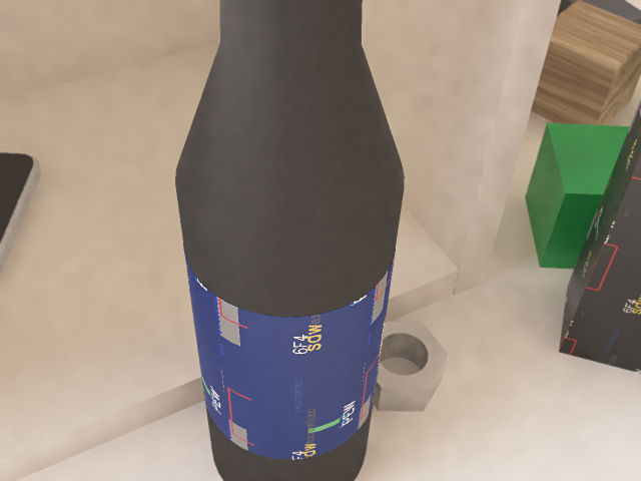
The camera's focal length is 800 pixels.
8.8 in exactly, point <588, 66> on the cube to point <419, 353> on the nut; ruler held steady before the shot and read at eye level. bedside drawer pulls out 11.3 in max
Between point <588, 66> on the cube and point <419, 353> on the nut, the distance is 8.8 in.
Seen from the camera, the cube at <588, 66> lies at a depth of 19.3 in.
